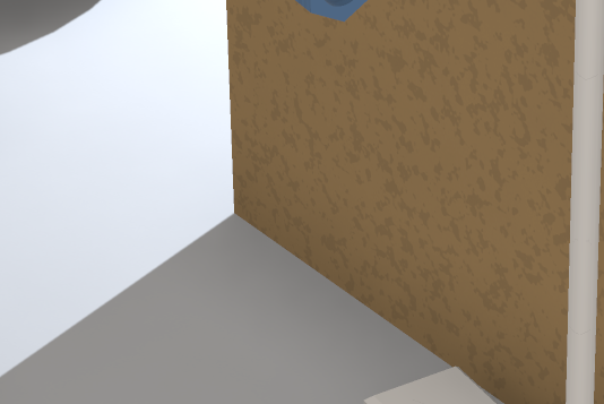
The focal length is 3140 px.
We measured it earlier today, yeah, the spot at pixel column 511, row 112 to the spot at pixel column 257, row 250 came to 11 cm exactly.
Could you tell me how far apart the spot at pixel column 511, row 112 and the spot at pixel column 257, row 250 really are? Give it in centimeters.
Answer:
You said it's 11 cm.
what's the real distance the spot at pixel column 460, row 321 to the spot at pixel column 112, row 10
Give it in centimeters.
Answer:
Straight line: 19 cm.
